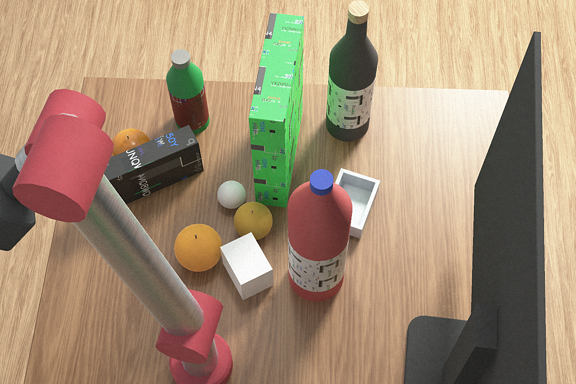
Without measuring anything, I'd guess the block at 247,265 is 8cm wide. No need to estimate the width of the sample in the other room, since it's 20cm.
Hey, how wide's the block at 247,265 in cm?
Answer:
6.2
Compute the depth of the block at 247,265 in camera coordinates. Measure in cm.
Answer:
128.5
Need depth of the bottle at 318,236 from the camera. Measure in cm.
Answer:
111.9
